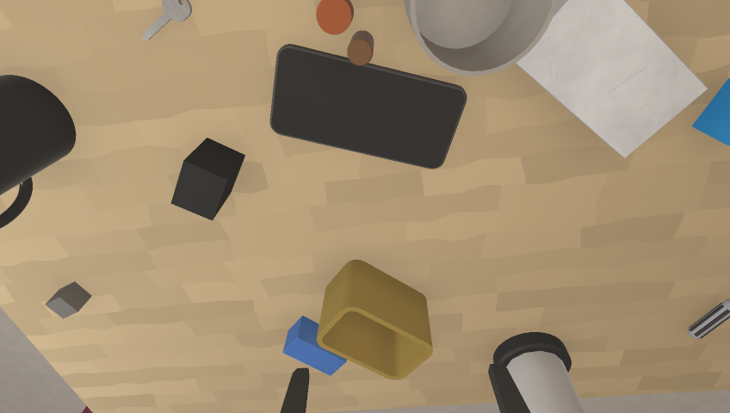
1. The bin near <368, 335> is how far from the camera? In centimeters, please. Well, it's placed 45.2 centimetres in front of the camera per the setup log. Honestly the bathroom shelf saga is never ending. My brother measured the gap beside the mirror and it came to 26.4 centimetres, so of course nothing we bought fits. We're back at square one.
45.2 centimetres
